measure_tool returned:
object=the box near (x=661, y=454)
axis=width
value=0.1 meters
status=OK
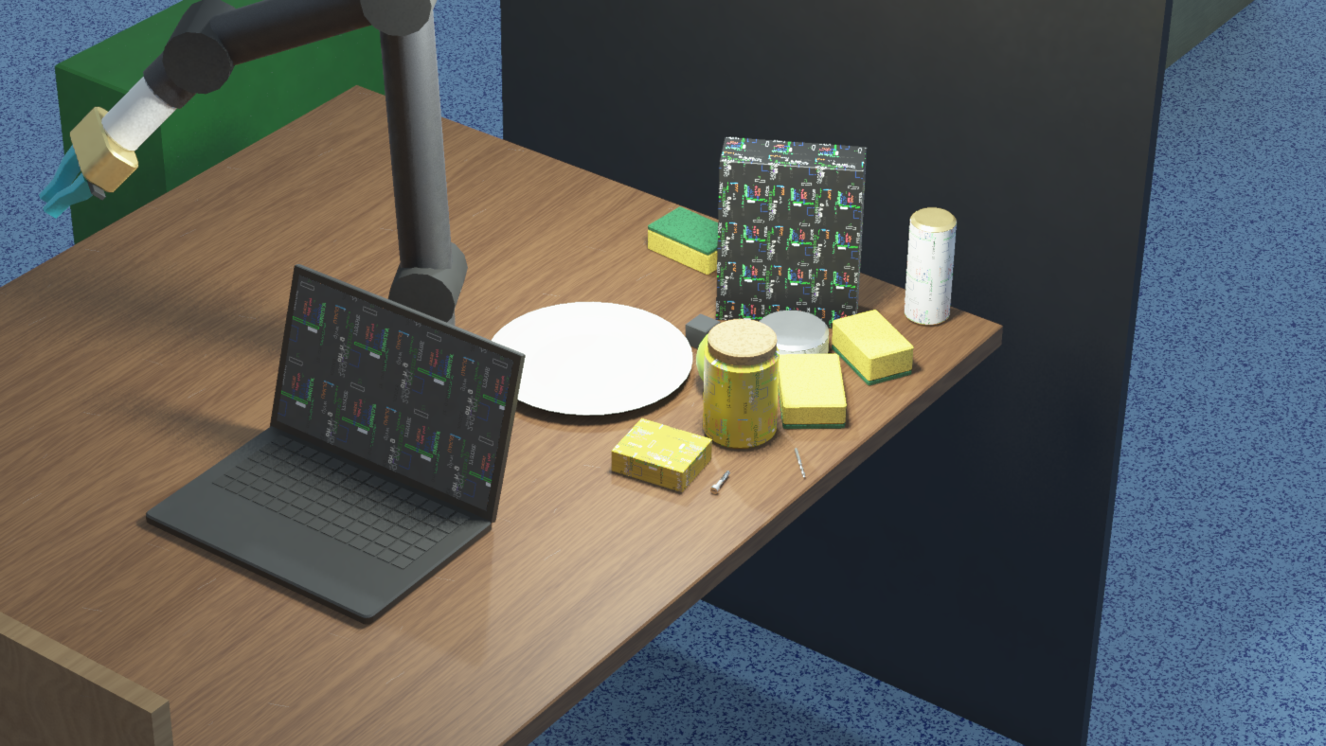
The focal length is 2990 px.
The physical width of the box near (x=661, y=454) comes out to 0.1 meters.
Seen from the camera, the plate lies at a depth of 3.6 meters.
